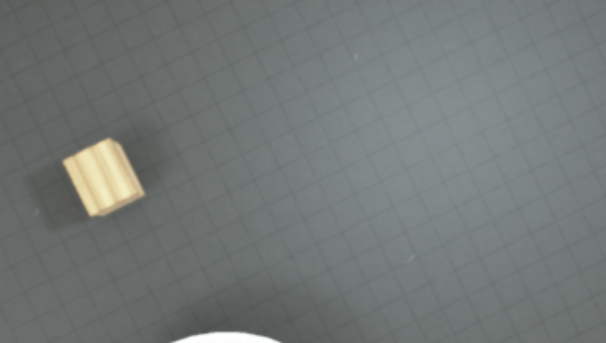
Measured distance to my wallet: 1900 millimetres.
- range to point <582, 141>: 415 millimetres
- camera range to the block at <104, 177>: 330 millimetres
